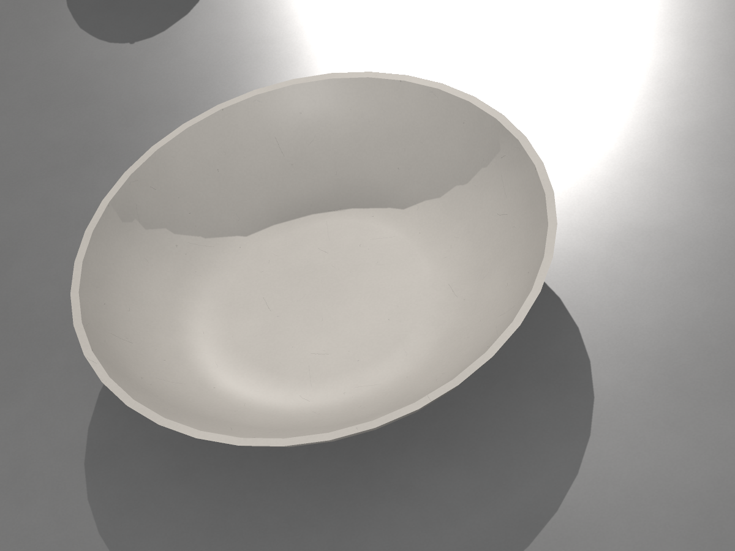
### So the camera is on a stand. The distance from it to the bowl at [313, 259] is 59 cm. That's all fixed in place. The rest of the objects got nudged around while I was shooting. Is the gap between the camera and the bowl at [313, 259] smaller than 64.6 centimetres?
yep

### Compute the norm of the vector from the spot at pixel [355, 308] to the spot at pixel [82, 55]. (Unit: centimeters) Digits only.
17.6

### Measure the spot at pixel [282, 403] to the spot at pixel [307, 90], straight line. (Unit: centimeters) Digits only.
11.3

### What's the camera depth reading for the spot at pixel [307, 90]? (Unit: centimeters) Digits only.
60.9

